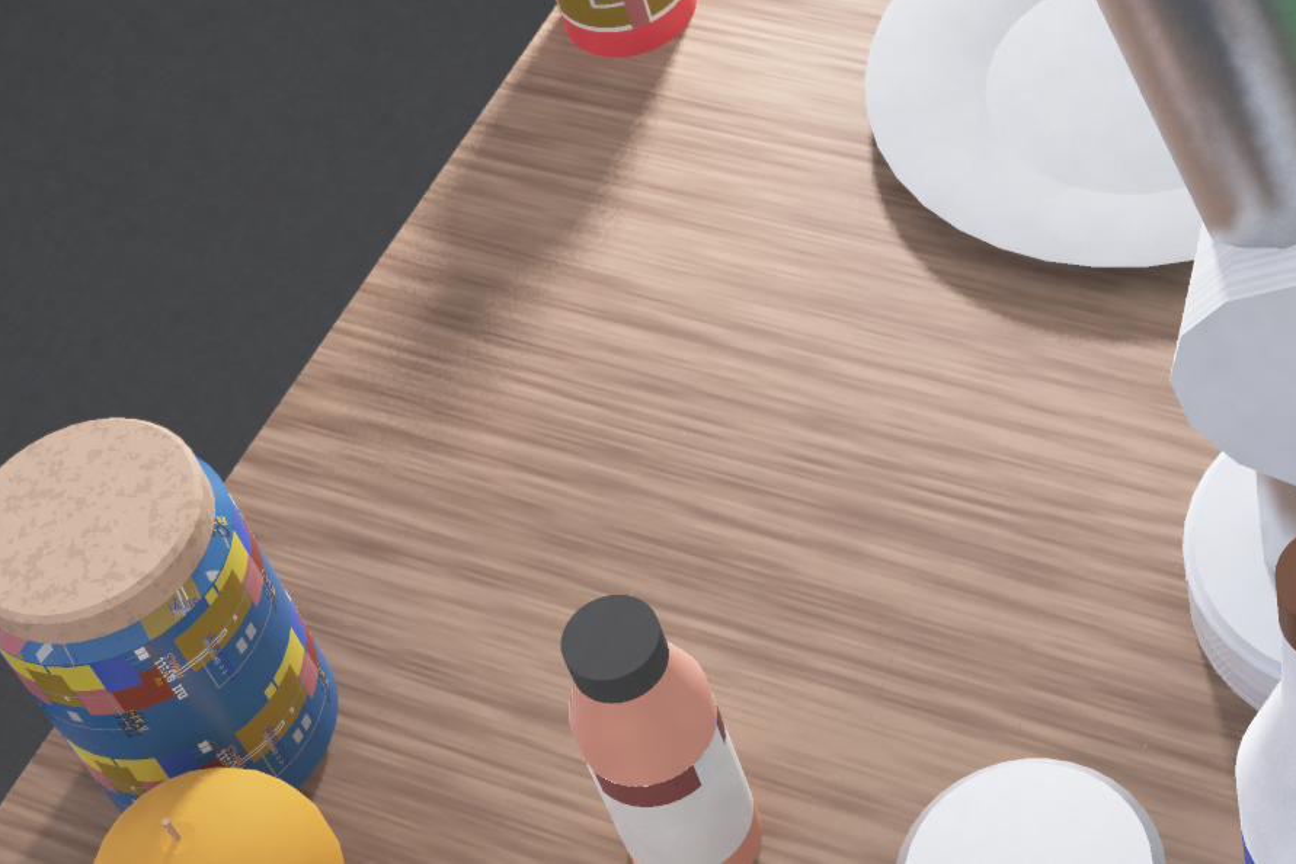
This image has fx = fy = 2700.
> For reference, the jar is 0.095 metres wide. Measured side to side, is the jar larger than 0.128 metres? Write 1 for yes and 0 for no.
0
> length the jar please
~0.141 metres
